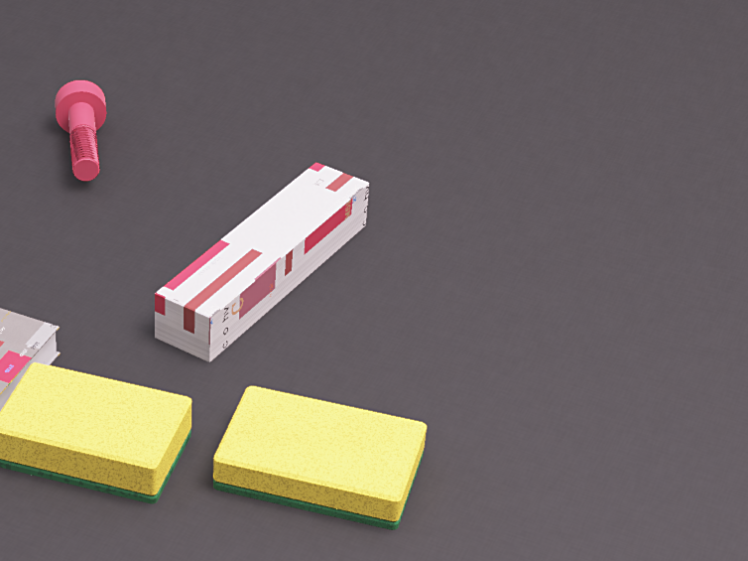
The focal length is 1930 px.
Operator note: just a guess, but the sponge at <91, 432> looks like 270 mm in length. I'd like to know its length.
roughly 111 mm
